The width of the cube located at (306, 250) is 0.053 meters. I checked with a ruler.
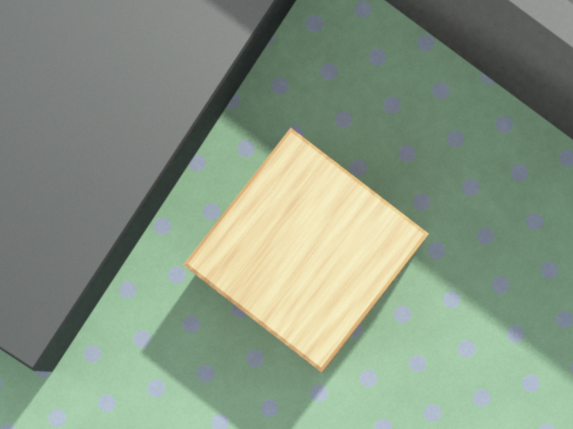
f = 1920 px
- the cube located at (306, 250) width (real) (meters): 0.053
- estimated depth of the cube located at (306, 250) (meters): 0.581
